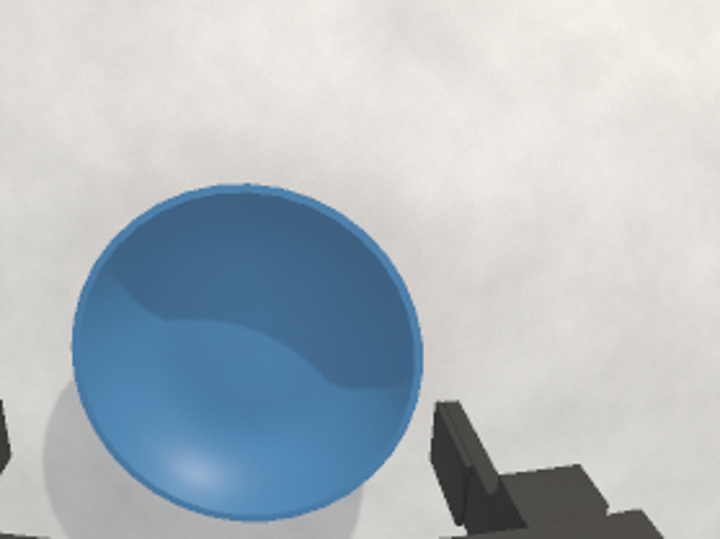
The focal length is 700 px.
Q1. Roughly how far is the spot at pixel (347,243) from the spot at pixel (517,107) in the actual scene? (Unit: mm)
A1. Approx. 85 millimeters

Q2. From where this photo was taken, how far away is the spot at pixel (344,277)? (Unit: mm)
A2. Approx. 257 millimeters

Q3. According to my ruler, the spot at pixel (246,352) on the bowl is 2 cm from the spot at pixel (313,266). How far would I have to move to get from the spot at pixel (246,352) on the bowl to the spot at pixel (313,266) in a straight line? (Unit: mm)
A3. 20 millimeters

